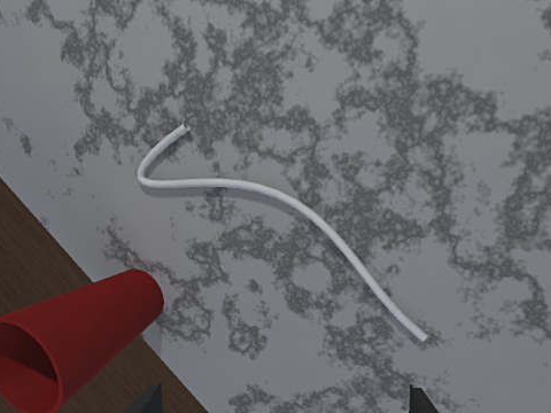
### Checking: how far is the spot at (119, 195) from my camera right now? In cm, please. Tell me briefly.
It's about 29.1 cm away.

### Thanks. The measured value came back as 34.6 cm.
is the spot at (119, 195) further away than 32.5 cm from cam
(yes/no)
yes

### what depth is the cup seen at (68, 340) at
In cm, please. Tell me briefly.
Depth: 26.1 cm.

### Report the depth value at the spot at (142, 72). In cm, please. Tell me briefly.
Depth: 30.6 cm.

